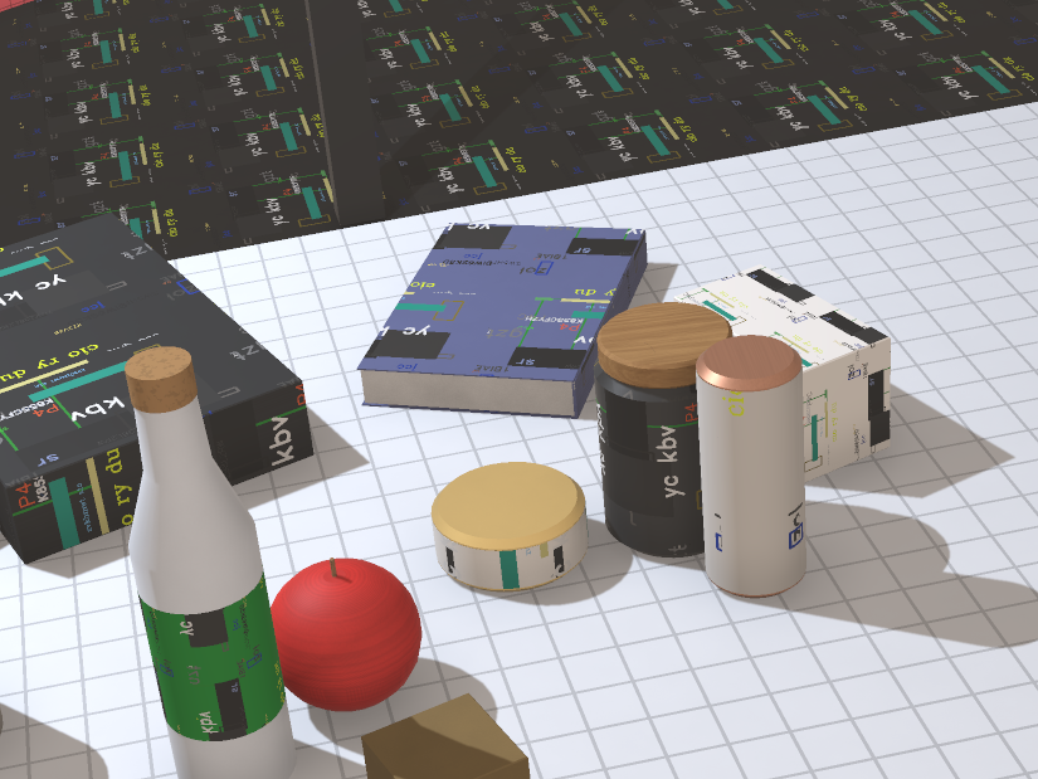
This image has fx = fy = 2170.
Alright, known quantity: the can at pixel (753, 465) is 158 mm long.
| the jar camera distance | 1287 mm |
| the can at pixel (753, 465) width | 58 mm |
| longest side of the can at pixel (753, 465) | 158 mm |
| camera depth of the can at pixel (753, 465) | 1243 mm |
